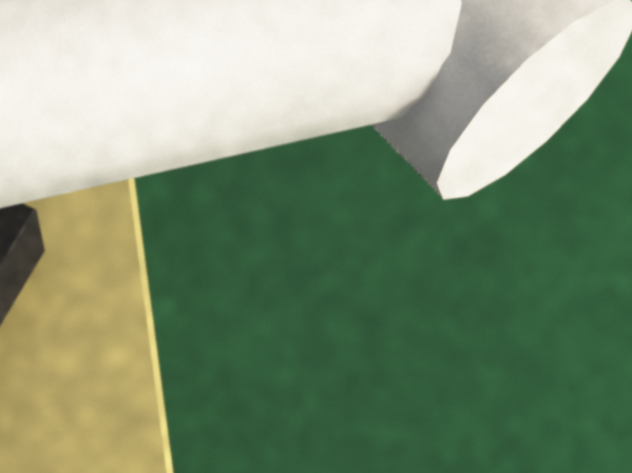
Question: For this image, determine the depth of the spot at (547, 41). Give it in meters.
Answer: 0.48 m.

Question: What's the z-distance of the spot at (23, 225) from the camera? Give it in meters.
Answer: 0.82 m.

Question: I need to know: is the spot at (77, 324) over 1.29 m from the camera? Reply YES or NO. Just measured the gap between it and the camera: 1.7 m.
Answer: YES.

